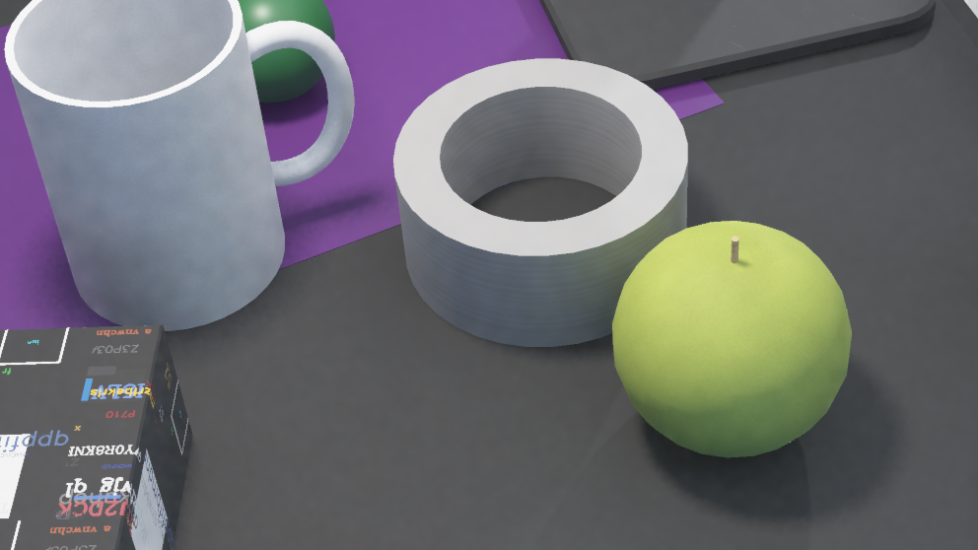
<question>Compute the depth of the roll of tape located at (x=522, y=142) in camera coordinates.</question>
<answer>29.1 inches</answer>
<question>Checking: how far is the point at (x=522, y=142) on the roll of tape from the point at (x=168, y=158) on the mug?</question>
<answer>6.1 inches</answer>
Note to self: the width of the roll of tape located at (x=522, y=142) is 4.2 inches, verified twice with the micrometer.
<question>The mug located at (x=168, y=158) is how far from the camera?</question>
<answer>25.4 inches</answer>
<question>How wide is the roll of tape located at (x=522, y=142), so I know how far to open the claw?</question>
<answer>4.2 inches</answer>
